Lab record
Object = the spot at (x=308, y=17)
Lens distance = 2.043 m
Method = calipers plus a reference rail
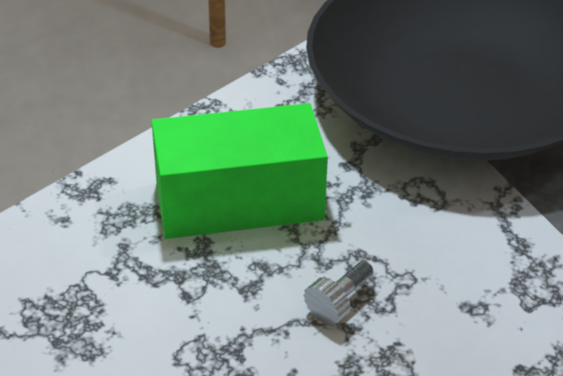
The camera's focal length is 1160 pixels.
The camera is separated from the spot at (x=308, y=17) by 2.043 m.
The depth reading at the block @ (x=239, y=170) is 0.486 m.
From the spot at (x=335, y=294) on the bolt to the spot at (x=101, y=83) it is 1.489 m.
